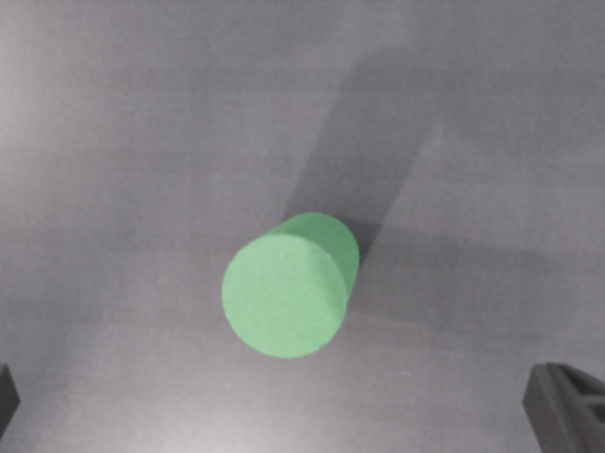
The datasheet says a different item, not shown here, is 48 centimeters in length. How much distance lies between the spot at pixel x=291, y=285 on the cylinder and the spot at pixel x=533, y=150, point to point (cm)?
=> 7.9 centimetres
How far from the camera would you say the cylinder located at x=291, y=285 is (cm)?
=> 12 centimetres
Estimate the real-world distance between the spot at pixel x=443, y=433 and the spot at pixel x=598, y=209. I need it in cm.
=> 7.5 centimetres
